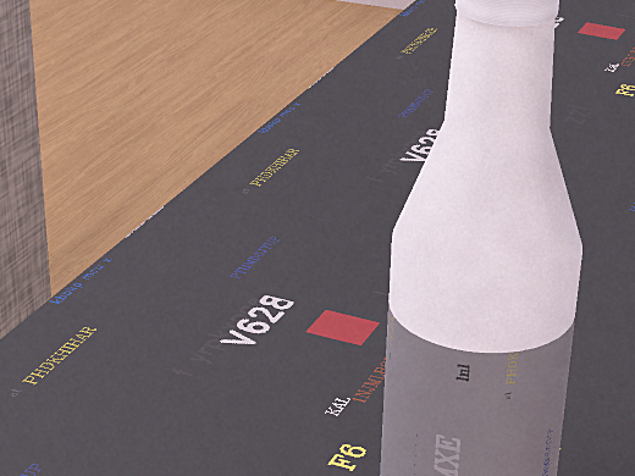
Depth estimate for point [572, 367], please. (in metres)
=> 0.712 m
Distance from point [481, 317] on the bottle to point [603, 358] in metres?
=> 0.239 m
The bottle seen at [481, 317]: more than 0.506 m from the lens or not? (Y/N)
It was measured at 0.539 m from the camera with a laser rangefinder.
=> Y
